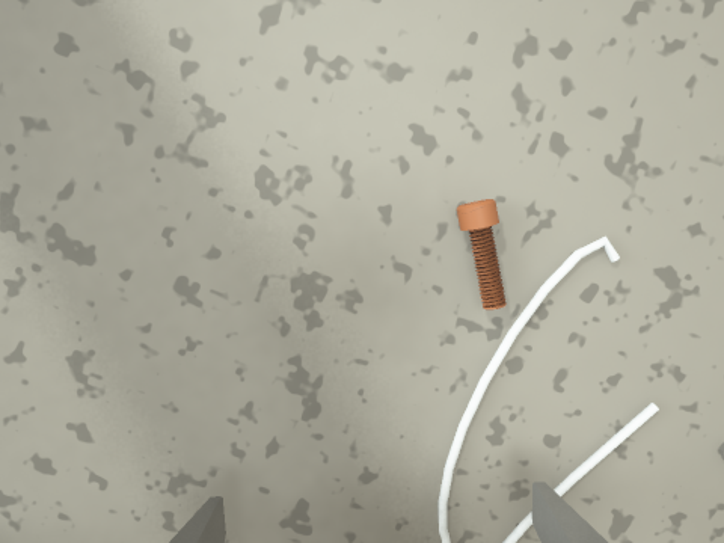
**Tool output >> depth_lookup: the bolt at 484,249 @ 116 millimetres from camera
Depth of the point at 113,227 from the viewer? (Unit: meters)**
Approx. 0.121 meters

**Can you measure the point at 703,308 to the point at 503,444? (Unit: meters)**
Approx. 0.065 meters

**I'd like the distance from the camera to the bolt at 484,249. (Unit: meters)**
0.116 meters

